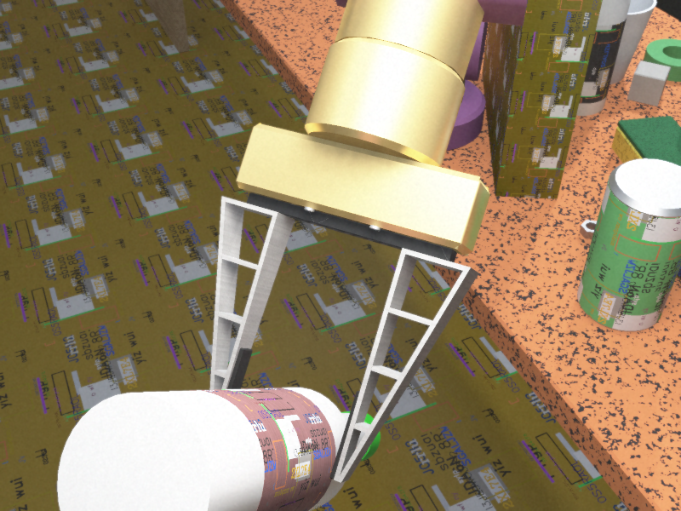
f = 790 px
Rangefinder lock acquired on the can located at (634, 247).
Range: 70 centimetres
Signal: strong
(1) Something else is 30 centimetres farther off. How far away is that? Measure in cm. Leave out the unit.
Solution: 100
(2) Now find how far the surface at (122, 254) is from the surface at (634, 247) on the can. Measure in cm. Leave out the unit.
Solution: 201.4
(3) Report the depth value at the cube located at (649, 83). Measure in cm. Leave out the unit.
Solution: 106.5
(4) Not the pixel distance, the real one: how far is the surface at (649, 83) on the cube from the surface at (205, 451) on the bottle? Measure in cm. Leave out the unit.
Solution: 93.1
